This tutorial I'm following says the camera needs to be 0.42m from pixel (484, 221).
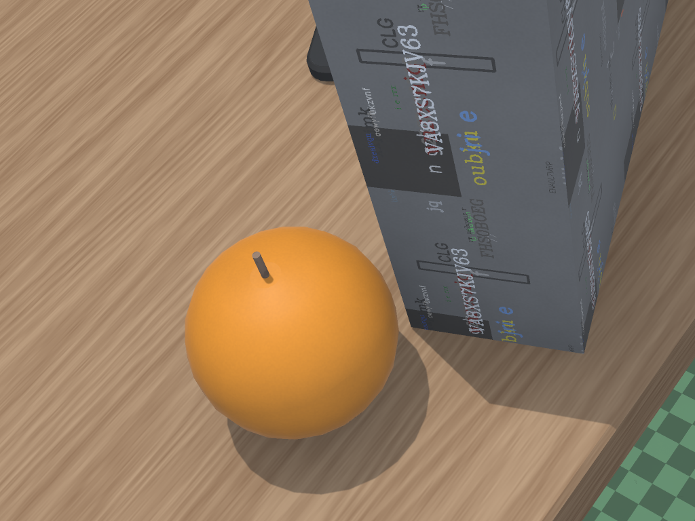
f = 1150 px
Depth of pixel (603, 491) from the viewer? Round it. 1.25m
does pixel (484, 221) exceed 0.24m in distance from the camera Yes
